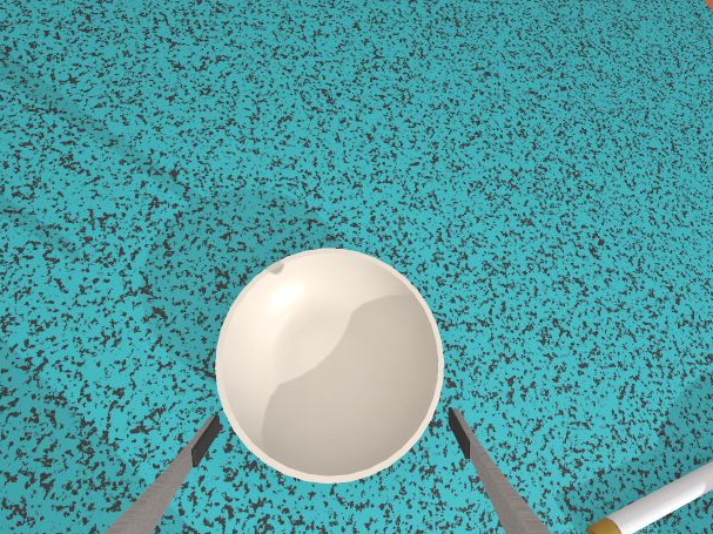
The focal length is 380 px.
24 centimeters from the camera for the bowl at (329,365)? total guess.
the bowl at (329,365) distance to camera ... 21 centimeters
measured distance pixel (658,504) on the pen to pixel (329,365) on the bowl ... 19.6 centimeters
